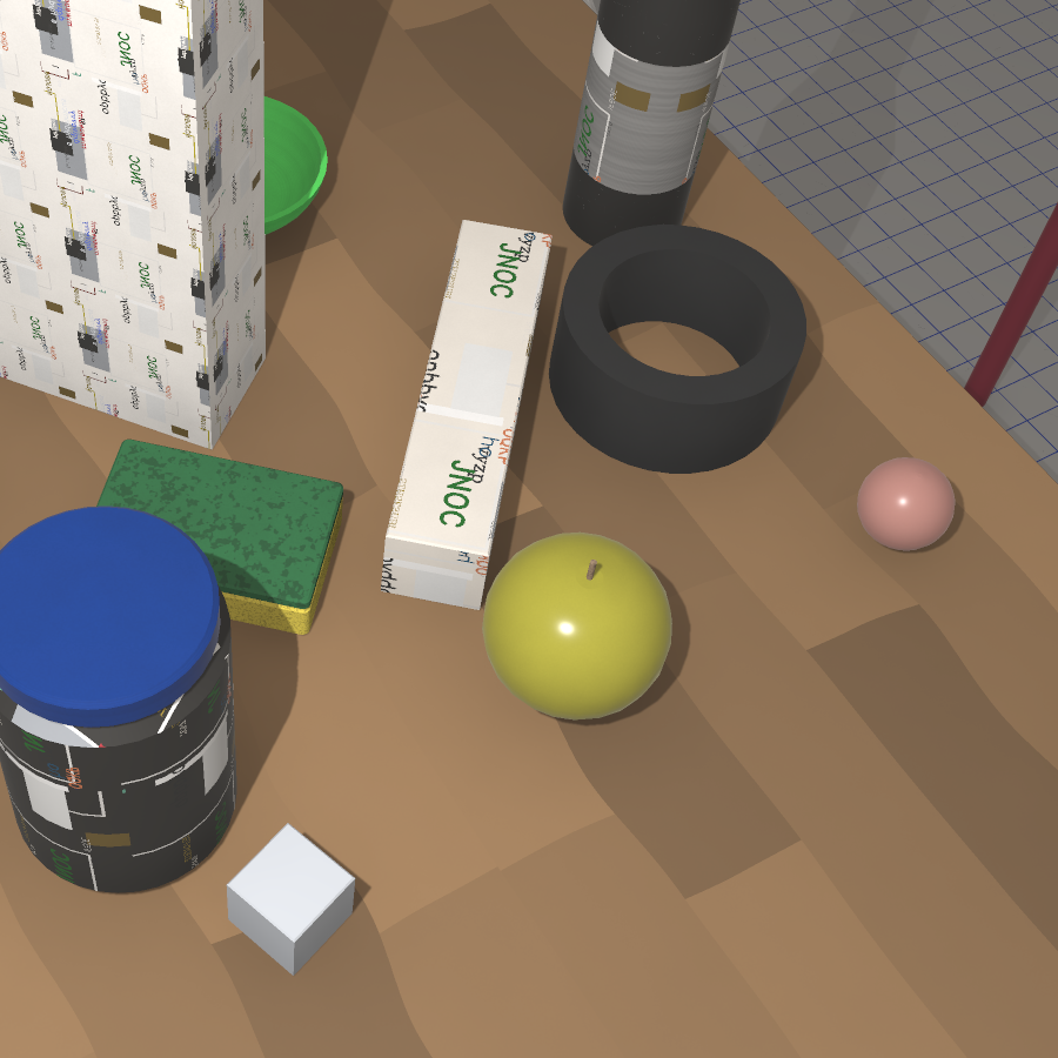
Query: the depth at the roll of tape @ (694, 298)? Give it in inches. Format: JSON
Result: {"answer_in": 31.4}
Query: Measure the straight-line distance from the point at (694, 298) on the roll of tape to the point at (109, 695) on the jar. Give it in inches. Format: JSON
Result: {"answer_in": 15.4}
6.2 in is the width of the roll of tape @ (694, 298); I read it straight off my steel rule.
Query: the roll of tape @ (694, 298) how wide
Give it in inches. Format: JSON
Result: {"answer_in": 6.2}
